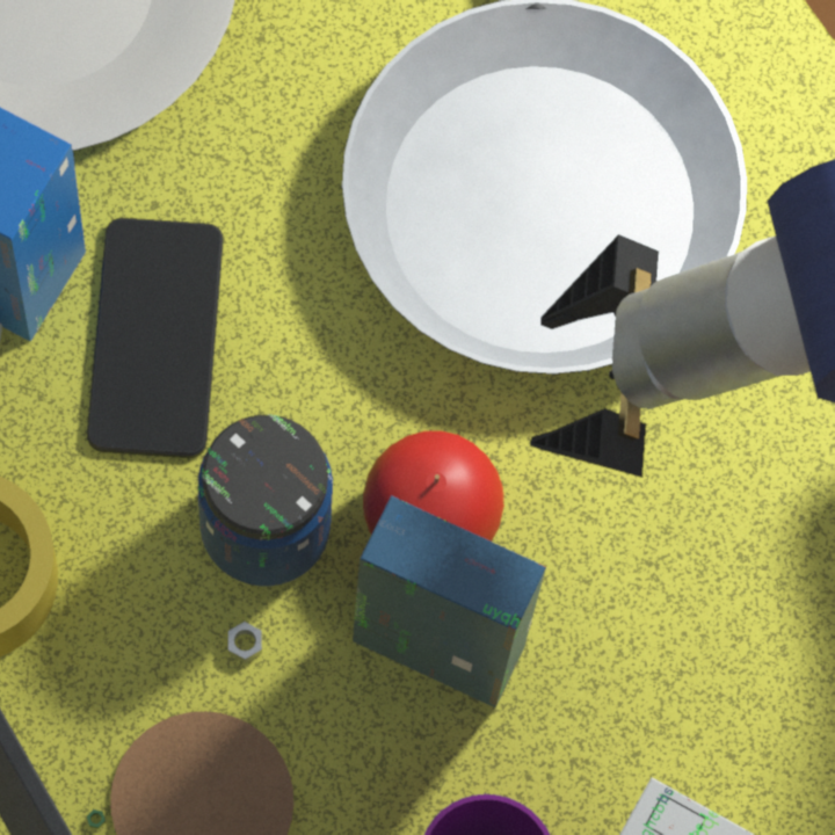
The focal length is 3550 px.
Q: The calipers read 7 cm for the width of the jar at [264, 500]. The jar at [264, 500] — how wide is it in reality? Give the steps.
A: Real size = 7.0 cm (from the question)
No estimate is needed, so the answer is 7.0 cm.
